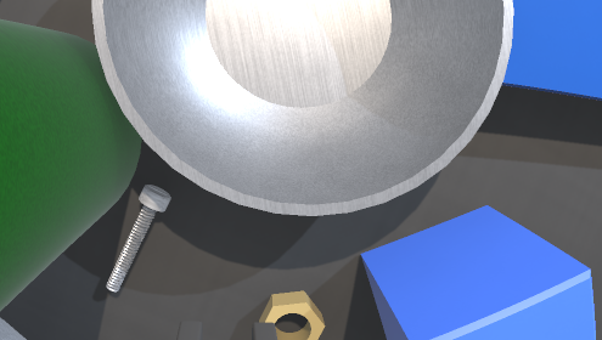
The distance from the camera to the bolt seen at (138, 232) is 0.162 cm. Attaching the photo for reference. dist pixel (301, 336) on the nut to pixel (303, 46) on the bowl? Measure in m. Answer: 0.097 m
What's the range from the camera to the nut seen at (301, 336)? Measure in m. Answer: 0.174 m
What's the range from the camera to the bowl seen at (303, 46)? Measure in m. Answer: 0.159 m
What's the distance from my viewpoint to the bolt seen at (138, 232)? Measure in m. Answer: That 0.162 cm doesn't fit this picture. I'd estimate 0.162 m.
